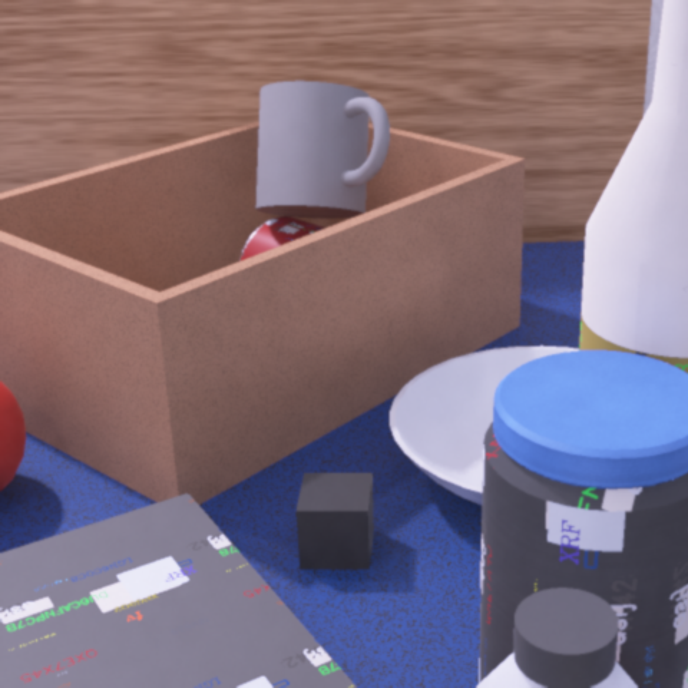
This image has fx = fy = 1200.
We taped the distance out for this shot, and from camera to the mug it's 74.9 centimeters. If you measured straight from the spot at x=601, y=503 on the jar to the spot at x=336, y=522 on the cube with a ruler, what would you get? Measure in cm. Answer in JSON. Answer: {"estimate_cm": 20.9}
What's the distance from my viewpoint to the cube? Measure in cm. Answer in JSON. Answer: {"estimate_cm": 56.9}
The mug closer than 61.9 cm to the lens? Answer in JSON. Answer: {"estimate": false}
